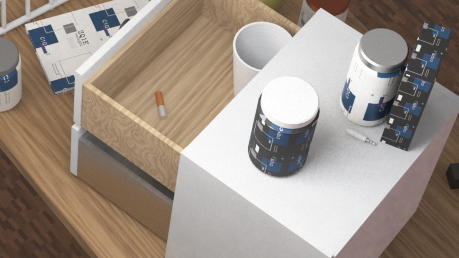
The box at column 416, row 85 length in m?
0.18 m
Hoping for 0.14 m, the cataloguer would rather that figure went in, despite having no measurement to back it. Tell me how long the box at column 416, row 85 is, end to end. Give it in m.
0.18 m
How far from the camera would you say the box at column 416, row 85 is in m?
1.76 m
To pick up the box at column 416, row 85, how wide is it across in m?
0.04 m
